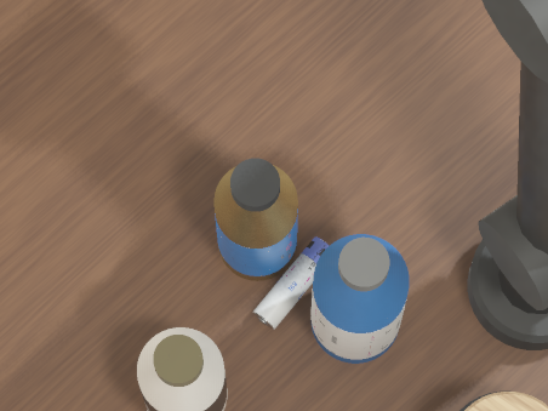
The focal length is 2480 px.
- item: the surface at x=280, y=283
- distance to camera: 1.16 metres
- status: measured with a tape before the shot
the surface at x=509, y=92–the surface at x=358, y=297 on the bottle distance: 0.18 metres
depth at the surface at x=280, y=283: 1.16 metres
